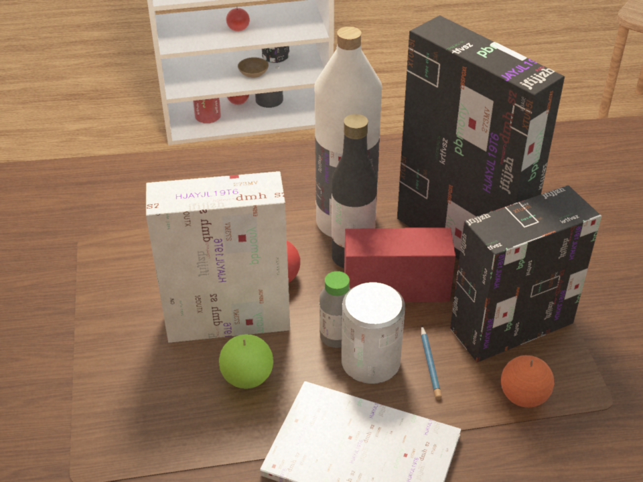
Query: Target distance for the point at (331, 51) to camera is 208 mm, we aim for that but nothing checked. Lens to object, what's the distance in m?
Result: 2.755
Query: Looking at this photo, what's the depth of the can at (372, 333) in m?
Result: 1.087
